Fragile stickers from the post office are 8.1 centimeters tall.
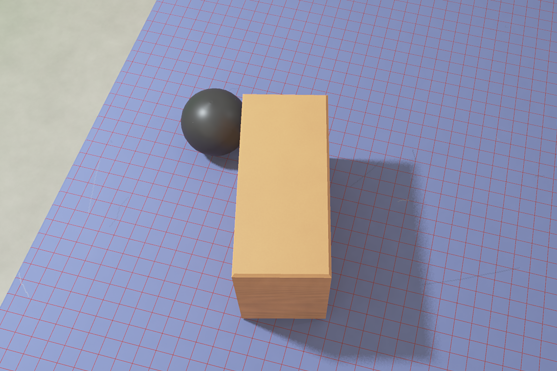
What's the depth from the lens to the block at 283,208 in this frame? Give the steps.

Physical size ≈ 4.9 cm
Edge pixels: (235, 206), (329, 206)
Apparent size = 329 - 235 = 94 px
Focal length ≈ 620 px
Distance from the camera = focal length · physical size / apparent size = 620 · 4.9 / 94 = 32.3 cm
